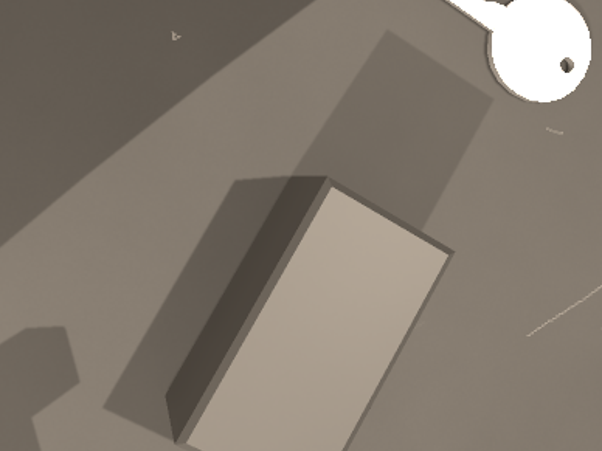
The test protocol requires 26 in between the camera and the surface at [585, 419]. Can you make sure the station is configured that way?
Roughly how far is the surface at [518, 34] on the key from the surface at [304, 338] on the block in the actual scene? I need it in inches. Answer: 3.9 in
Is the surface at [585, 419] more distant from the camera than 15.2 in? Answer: No
